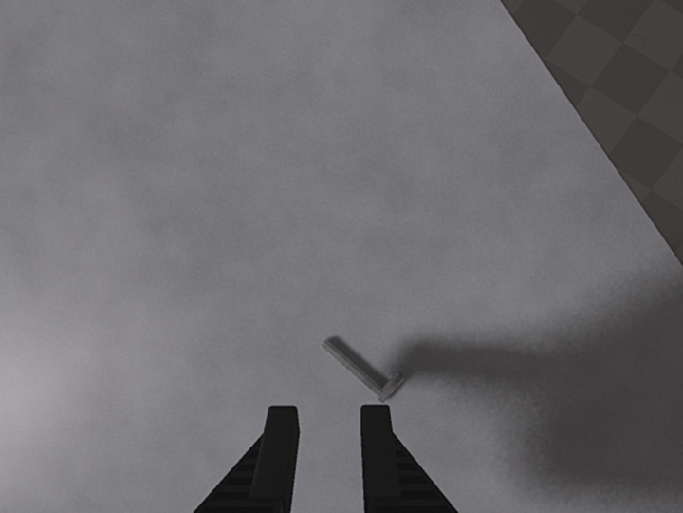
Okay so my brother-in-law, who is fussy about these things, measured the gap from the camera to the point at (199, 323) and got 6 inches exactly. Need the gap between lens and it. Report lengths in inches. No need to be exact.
6 inches
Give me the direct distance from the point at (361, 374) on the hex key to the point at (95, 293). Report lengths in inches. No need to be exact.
Around 5 inches
